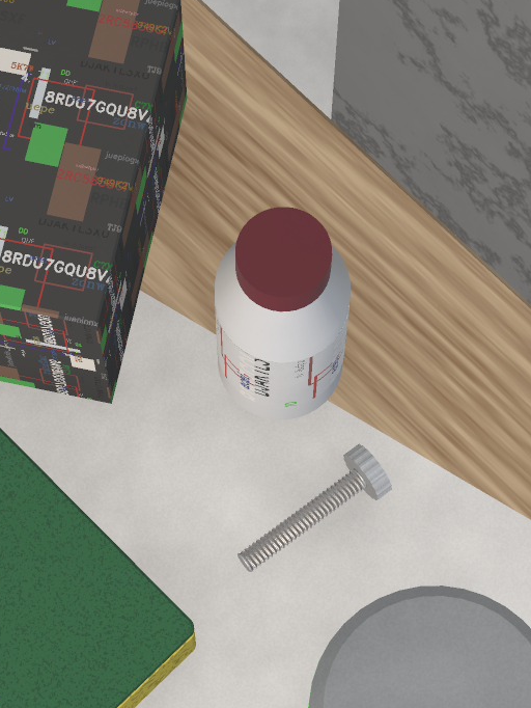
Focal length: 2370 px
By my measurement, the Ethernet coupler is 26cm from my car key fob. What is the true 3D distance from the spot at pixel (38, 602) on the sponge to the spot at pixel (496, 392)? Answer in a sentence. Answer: Taking depth into account, the spot at pixel (38, 602) on the sponge and the spot at pixel (496, 392) are 17.7cm apart.
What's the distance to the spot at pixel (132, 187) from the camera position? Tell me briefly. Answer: The spot at pixel (132, 187) sits 76.2cm from the camera.
